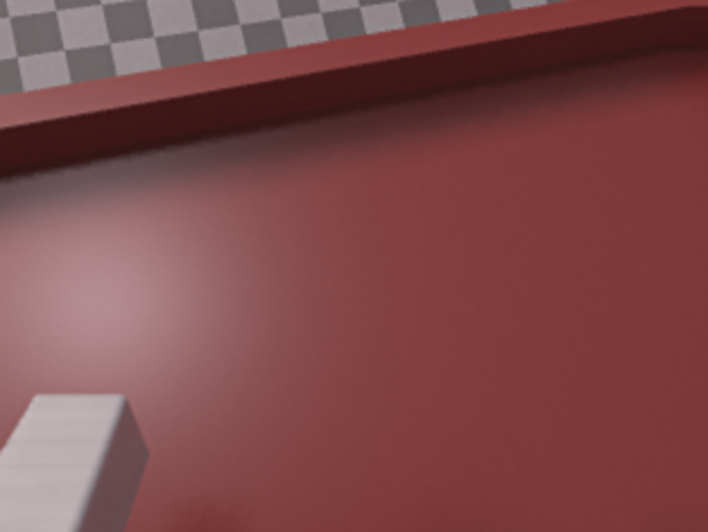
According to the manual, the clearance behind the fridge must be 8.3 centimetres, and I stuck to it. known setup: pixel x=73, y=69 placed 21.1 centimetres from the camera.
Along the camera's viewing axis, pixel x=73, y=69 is 21.1 centimetres out.
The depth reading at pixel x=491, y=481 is 20.3 centimetres.
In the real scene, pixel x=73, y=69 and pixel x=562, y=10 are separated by 9.4 centimetres, point to point.
